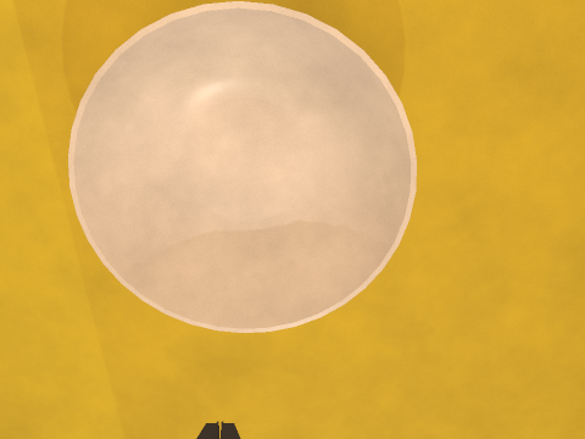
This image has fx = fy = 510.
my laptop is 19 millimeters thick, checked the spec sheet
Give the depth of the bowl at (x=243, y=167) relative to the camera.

315 millimeters

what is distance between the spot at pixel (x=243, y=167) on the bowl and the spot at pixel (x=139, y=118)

68 millimeters

